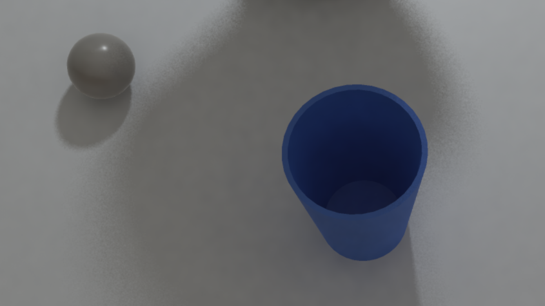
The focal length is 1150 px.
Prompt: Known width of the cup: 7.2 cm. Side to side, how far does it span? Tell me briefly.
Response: In reality, the cup is 7.2 cm wide.

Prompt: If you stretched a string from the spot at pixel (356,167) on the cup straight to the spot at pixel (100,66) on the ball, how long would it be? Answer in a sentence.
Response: The Euclidean distance from the spot at pixel (356,167) on the cup to the spot at pixel (100,66) on the ball measures 16.1 cm.

